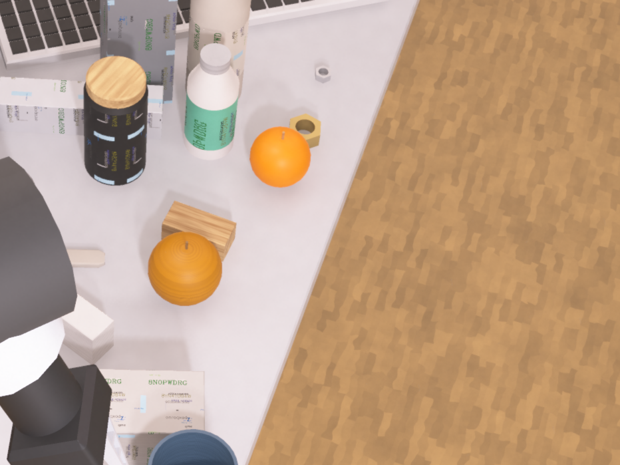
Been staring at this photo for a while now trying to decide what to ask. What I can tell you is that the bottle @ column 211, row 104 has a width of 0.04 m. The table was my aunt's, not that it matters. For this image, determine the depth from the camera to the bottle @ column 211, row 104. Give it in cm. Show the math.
Actual size = 4.0 cm, as given
Edges: (186, 99), (236, 103)
Size in the image = √((236 − 186)² + (103 − 99)²) = 50 px
Focal length ≈ 1630 px
Distance from the camera = focal length × actual size / size in the image = 1630 × 4.0 / 50 = 130.4 cm
